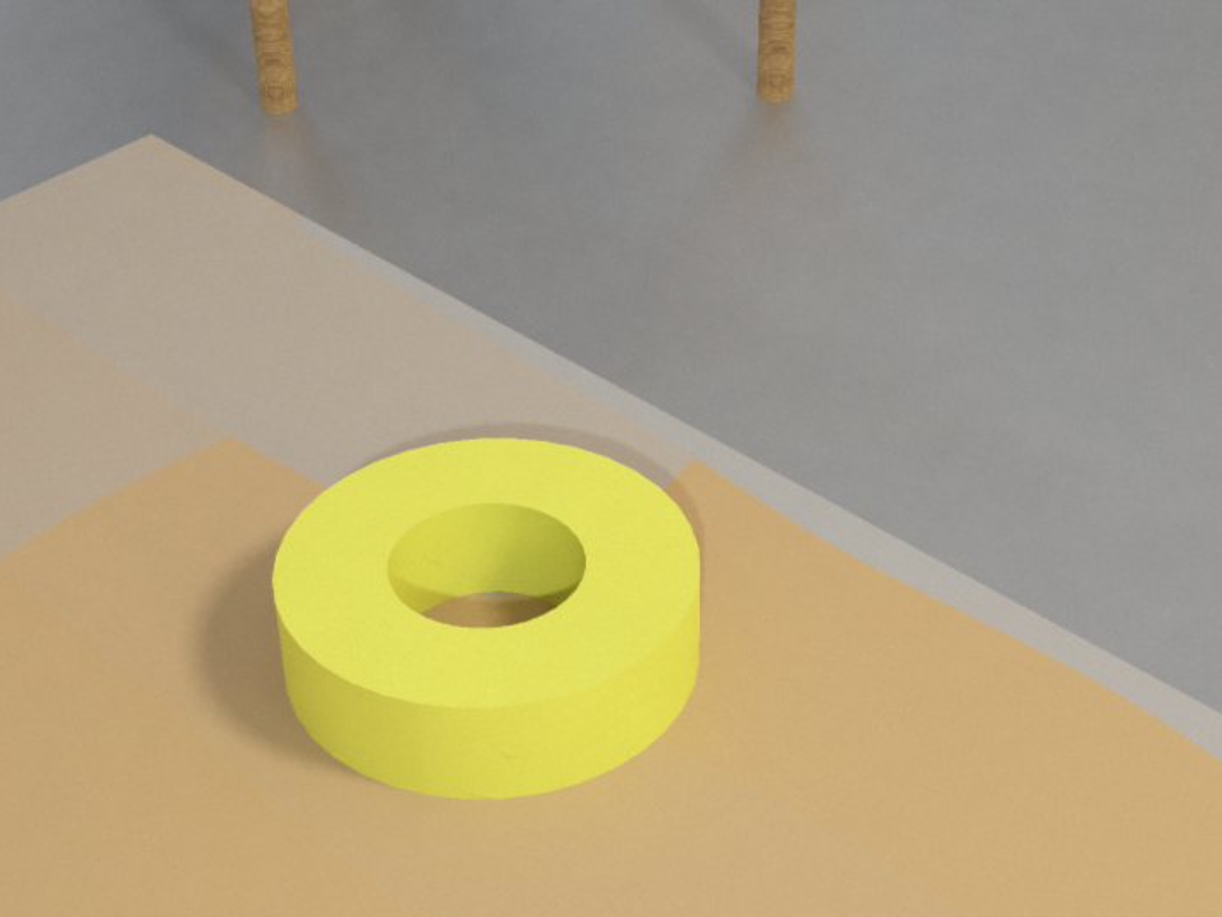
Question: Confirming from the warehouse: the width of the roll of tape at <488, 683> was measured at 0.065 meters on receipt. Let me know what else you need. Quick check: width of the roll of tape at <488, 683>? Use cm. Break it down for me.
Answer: Real size: about 6.5 cm (given)
There's nothing to calculate: the width is 6.5 cm.
